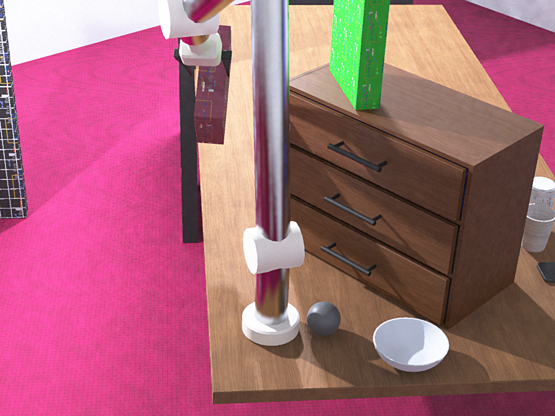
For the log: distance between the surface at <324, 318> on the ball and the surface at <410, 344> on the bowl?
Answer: Approximately 0.18 m.
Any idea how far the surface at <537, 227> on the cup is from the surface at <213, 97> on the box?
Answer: The distance is about 0.76 m.
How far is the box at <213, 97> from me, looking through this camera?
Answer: Roughly 2.08 m from the viewpoint.
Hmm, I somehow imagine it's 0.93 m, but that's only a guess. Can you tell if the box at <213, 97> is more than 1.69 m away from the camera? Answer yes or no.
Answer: yes
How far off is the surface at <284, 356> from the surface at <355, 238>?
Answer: It comes to 0.31 m.
